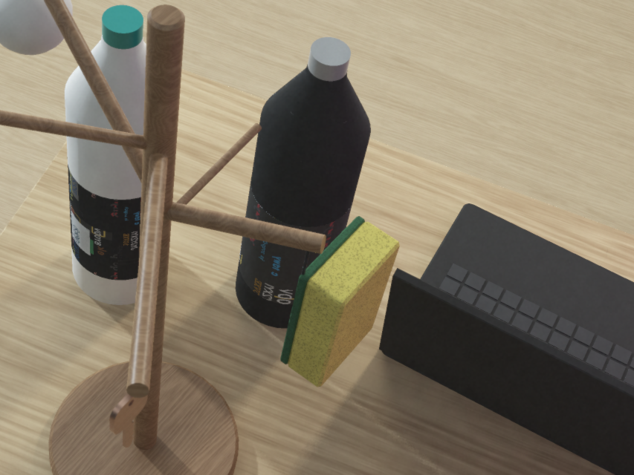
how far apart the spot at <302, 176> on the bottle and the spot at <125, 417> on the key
Estimated: 14.8 inches.
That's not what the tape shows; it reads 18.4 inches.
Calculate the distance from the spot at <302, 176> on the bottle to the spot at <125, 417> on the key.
It's 18.4 inches.
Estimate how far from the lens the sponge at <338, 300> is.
That's 35.4 inches.
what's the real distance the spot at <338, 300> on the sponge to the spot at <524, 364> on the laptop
12.1 inches
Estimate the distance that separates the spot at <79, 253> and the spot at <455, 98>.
It comes to 75.2 inches.
